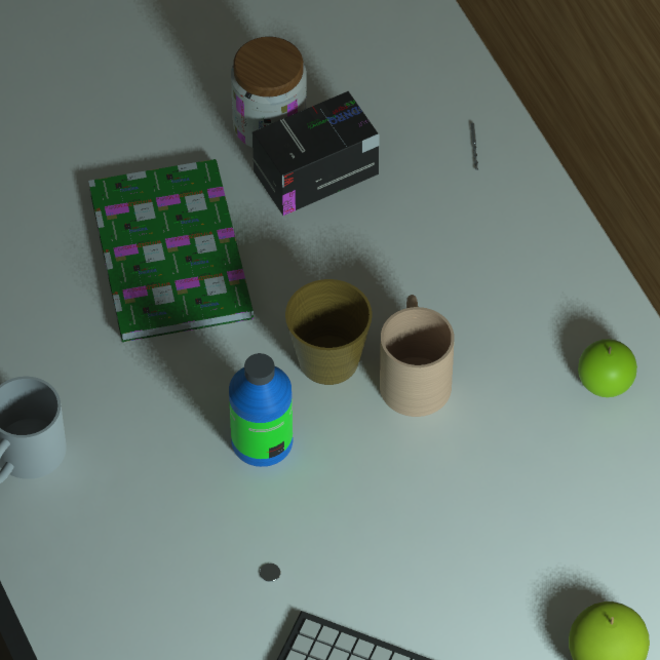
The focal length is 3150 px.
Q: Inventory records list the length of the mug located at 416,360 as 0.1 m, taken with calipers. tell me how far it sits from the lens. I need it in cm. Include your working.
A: Actual size: about 10.0 cm (as stated)
Opposite edges: (414, 416), (418, 307)
Apparent size = sqrt((418 - 414)^2 + (416 - 307)^2) = 109 px
Depth = focal length * actual size / apparent size = 3150 * 10.0 / 109 = 289.0 cm
